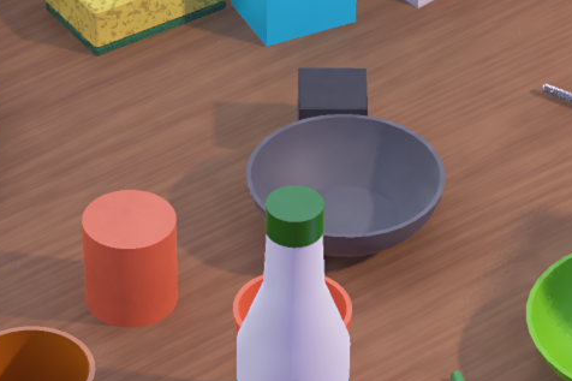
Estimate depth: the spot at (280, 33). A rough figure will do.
About 7 feet
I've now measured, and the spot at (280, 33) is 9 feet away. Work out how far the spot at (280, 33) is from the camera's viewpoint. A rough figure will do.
9 feet
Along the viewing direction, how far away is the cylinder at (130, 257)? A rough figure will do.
About 8 feet
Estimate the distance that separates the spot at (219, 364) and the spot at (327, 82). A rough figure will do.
About 1 foot
